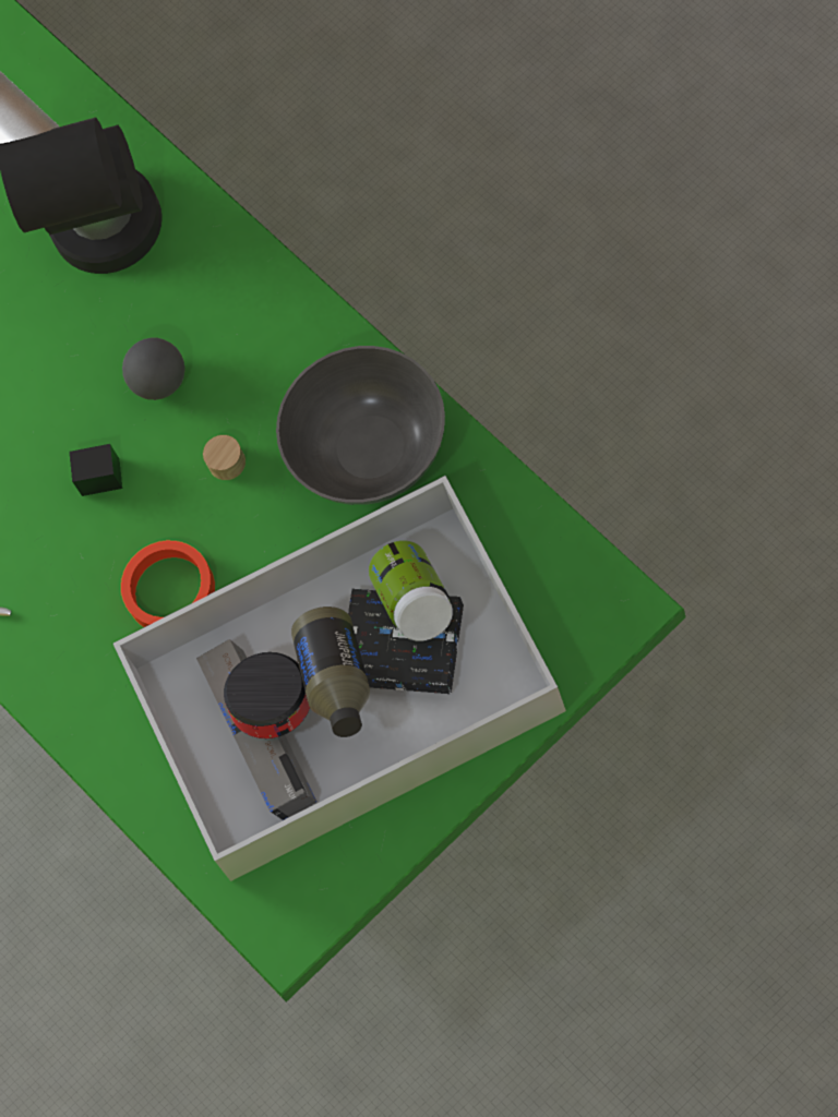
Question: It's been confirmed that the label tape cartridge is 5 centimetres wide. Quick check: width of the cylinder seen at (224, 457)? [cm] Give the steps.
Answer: Depth ≈ 337.1 cm
Edge pixels: (207, 465), (240, 449)
Apparent span = sqrt((240 - 207)^2 + (465 - 449)^2) = 37 px
Focal length ≈ 3200 px
True span = depth * apparent span / focal length = 337.1 * 37 / 3200 = 3.9 cm
